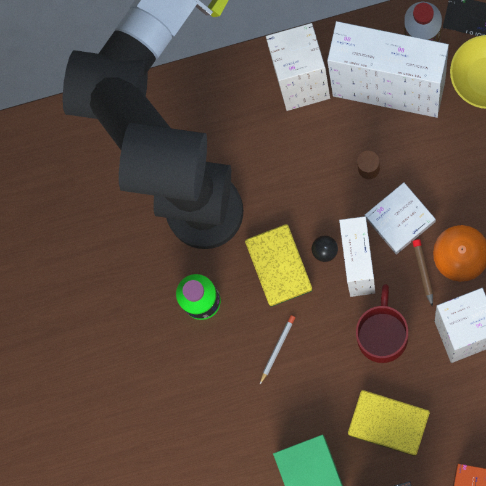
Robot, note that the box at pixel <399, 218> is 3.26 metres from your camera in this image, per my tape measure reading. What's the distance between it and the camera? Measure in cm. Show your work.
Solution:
Distance ≈ 326.0 cm (from the question)
So the depth is 326.0 cm.
